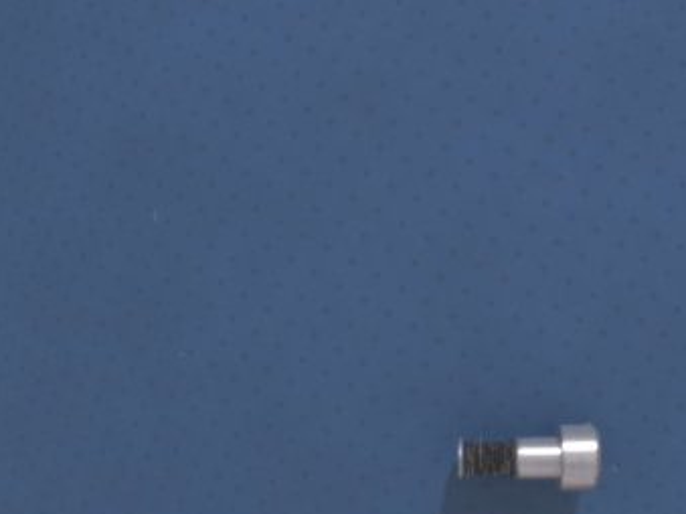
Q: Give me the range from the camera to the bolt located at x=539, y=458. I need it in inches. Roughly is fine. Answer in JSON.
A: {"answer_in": 6}
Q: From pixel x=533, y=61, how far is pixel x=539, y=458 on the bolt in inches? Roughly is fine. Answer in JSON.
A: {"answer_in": 4}
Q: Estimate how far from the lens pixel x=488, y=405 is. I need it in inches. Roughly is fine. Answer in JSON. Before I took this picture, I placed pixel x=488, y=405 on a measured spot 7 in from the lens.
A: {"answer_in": 7}
